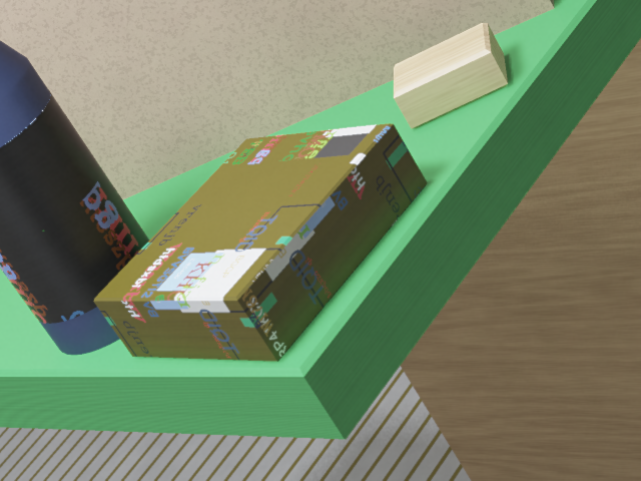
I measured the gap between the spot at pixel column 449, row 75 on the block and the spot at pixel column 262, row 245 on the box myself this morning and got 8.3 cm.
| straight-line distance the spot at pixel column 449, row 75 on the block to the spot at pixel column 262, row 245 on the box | 8.3 cm |
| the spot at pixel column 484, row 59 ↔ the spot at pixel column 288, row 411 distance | 11.3 cm |
